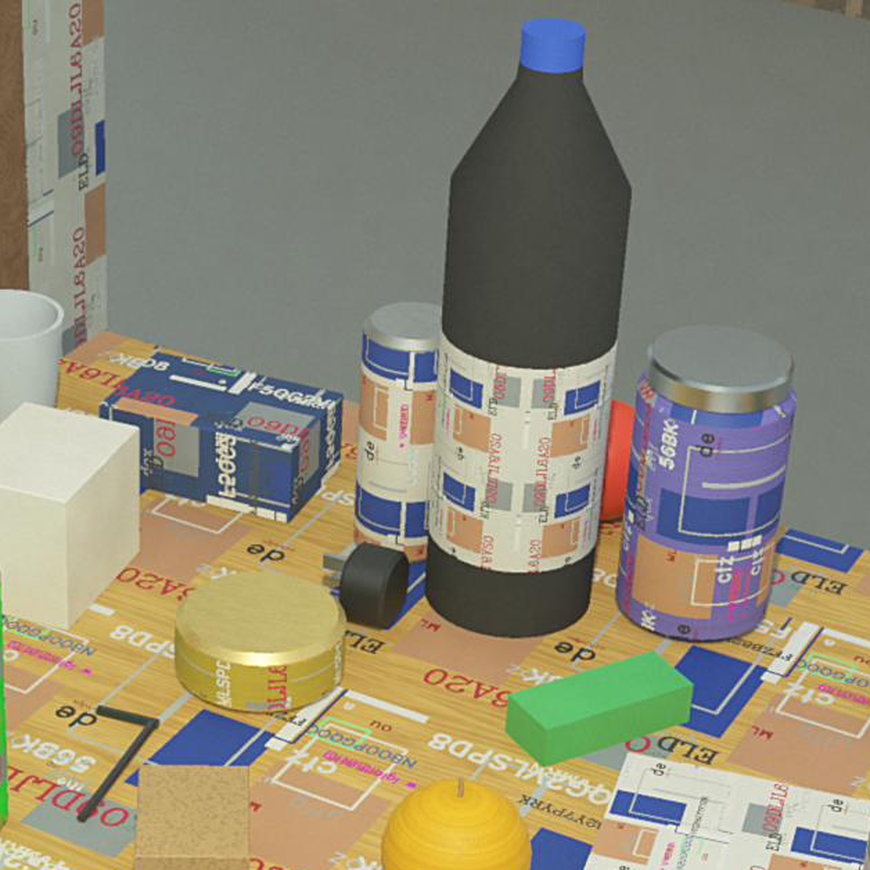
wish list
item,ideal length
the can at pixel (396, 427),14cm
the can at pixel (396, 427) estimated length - 13cm
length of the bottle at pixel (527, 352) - 32cm
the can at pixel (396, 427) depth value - 137cm
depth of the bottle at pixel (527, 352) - 128cm
